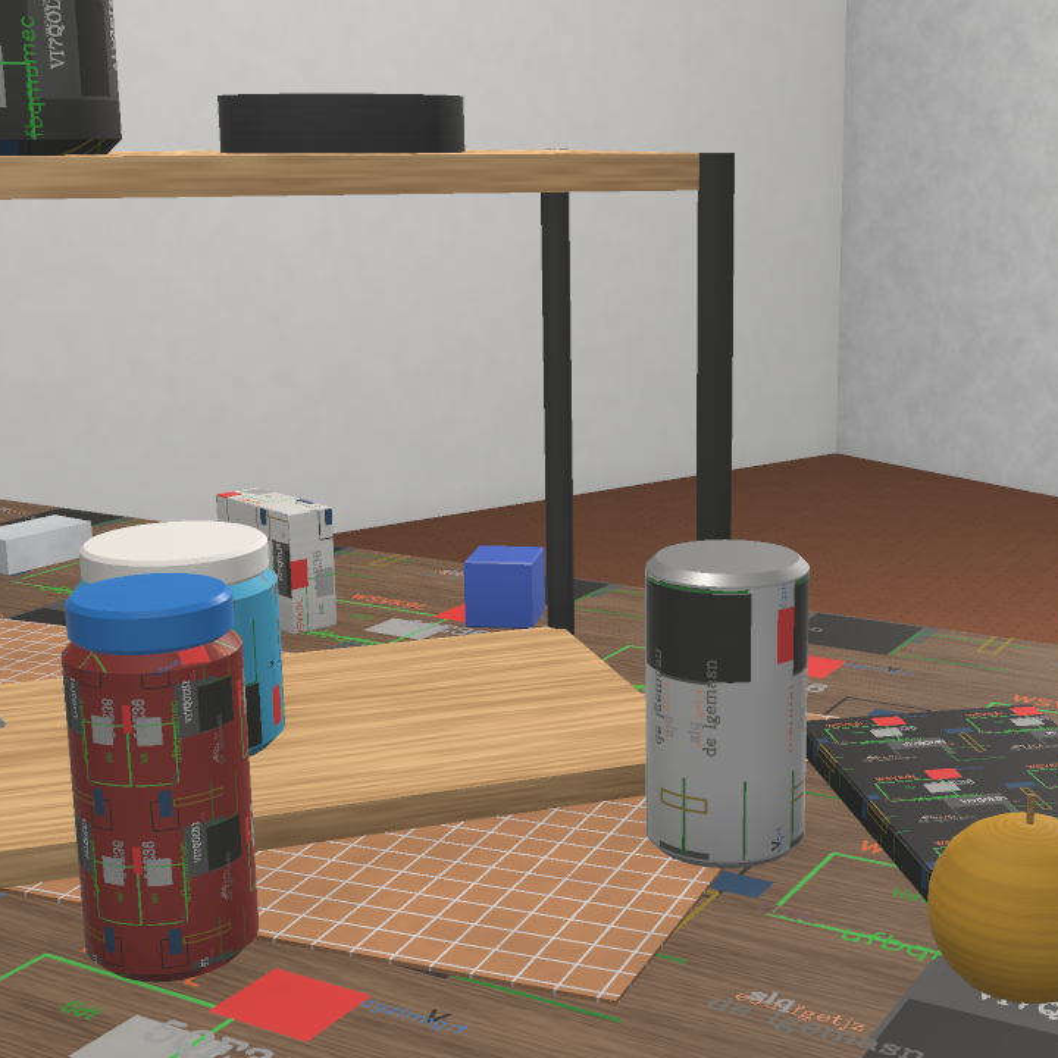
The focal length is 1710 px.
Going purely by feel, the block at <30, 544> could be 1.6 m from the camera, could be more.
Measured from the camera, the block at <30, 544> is 1.165 m away.
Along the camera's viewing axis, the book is 0.749 m out.
